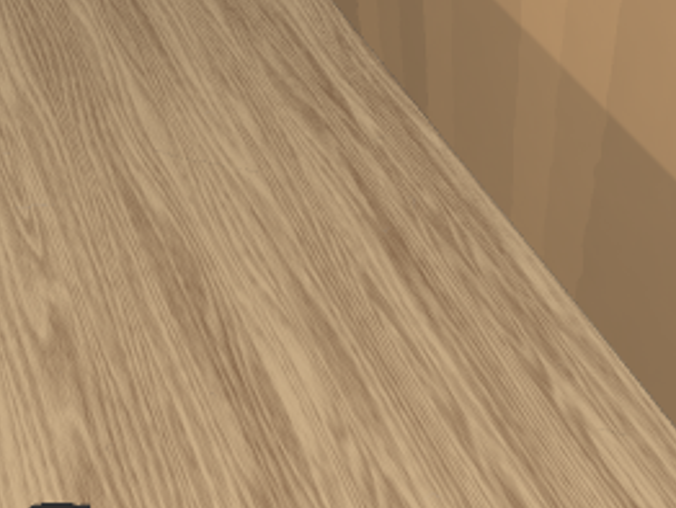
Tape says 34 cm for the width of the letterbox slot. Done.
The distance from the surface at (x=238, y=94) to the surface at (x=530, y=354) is 23.8 cm.
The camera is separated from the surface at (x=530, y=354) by 36.3 cm.
